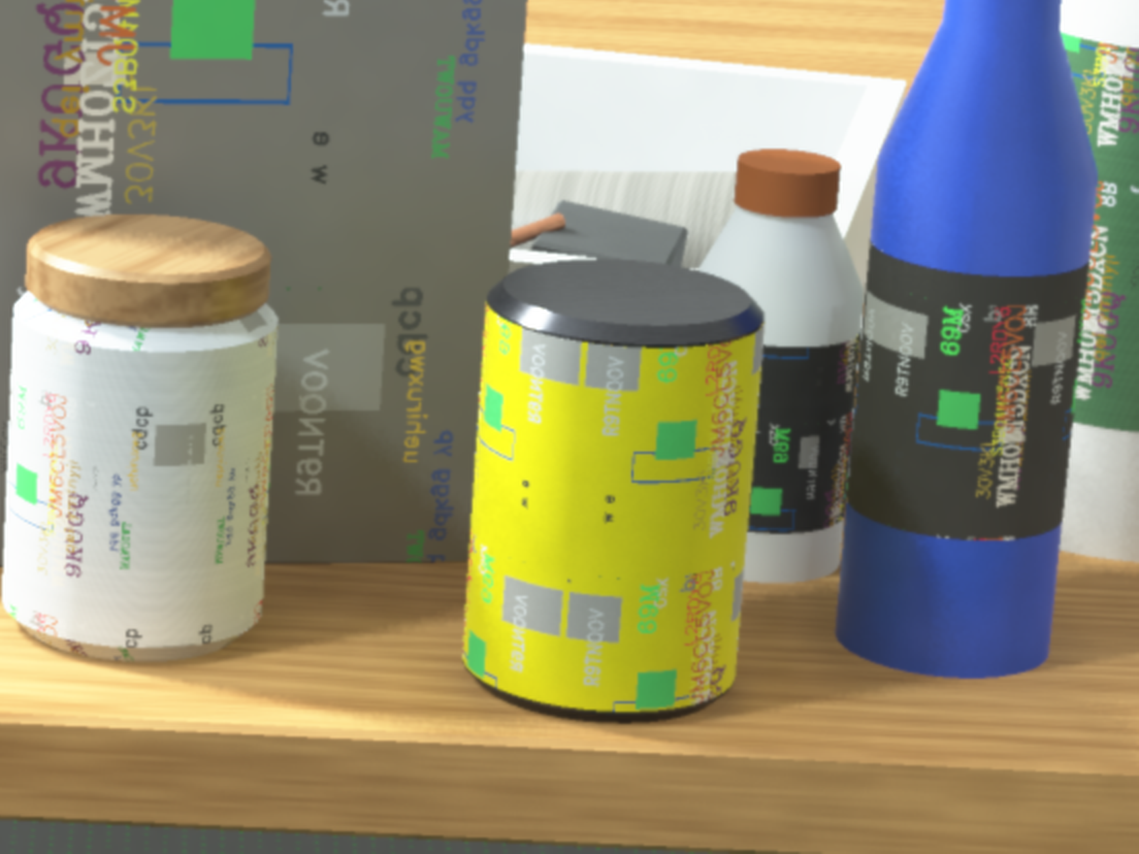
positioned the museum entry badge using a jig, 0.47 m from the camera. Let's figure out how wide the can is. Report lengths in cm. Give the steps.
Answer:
Depth ≈ 129.3 cm
Edges: (475, 479), (747, 502)
Apparent size = √((747 − 475)² + (502 − 479)²) = 273 px
Focal length ≈ 4870 px
Real size = depth × apparent size ÷ focal length = 129.3 × 273 ÷ 4870 = 7.2 cm
